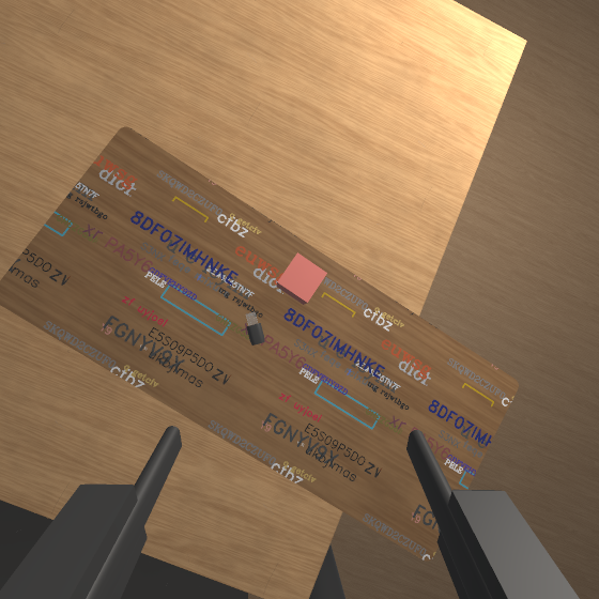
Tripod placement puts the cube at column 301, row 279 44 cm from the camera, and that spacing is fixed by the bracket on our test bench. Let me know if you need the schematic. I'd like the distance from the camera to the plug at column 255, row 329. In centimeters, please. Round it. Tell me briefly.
46 cm.

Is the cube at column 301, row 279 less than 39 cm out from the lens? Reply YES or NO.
NO

